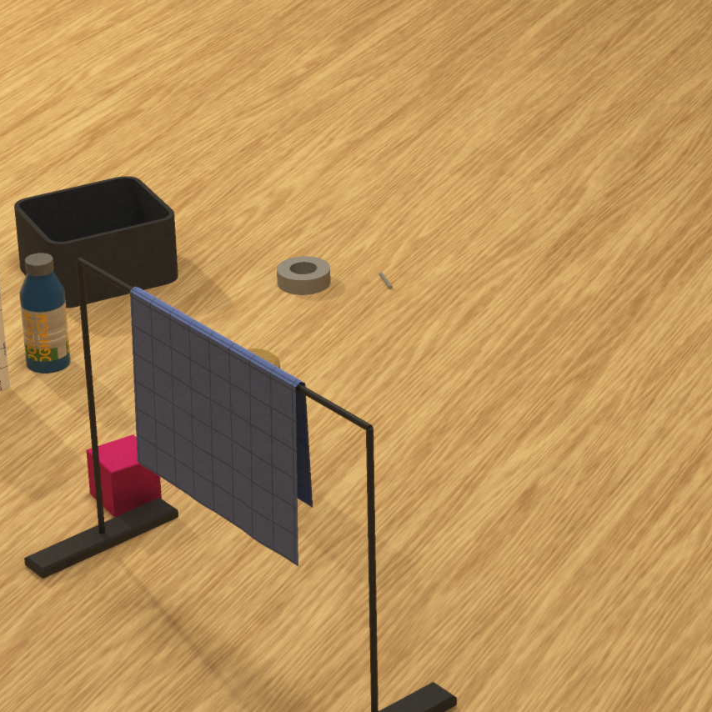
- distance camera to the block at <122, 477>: 2.29 meters
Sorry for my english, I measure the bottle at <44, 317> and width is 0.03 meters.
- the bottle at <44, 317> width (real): 0.03 meters
